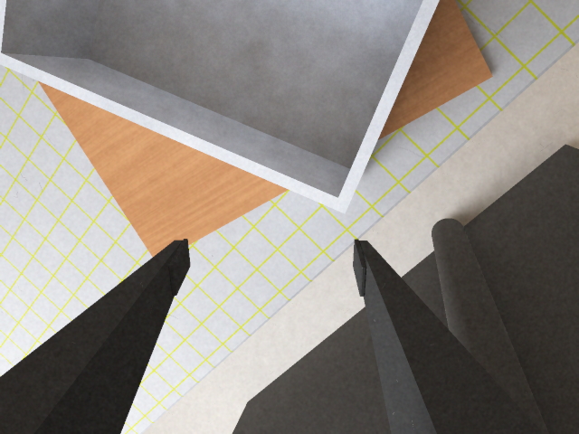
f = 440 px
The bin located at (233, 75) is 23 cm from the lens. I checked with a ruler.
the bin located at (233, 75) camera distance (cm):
23
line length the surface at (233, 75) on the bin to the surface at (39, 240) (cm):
18.2
